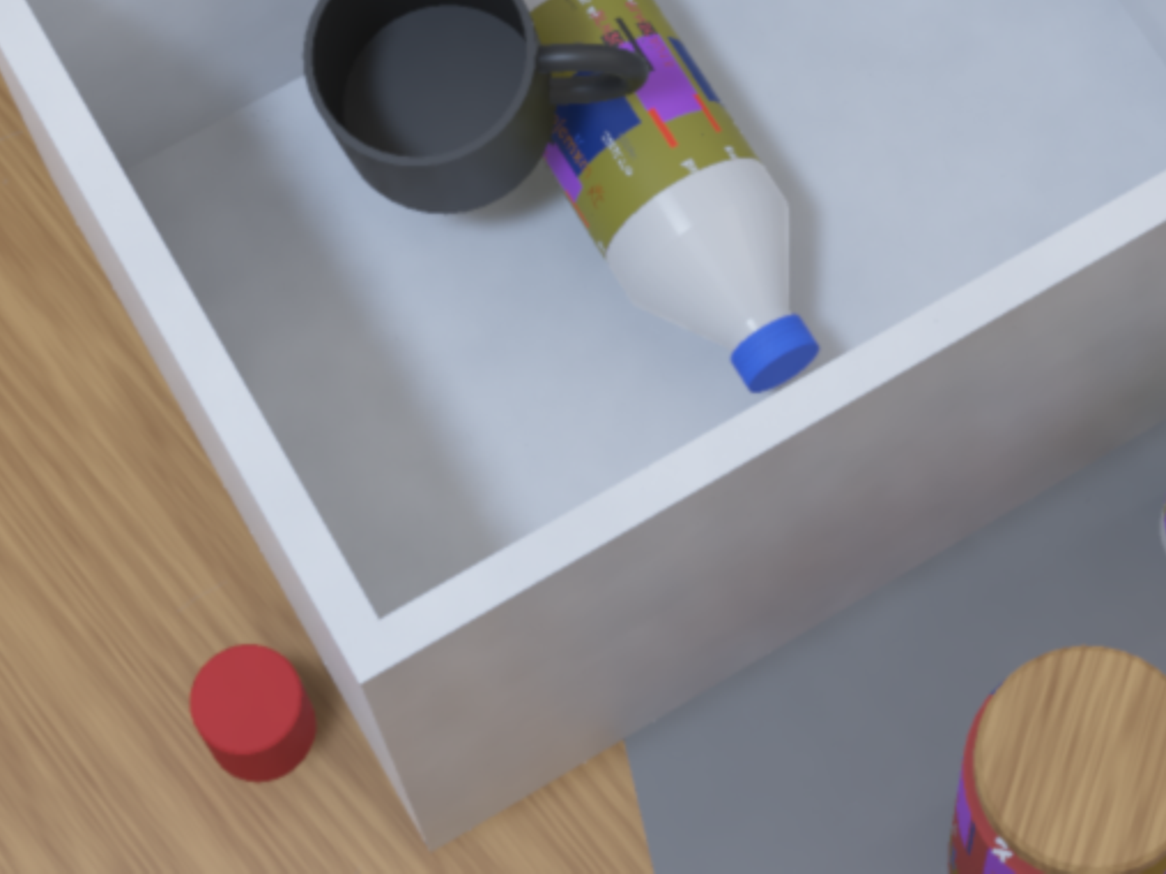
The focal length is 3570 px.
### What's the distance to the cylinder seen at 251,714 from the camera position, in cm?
Approx. 123cm.

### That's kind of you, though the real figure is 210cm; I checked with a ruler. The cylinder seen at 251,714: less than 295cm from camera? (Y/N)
Y.

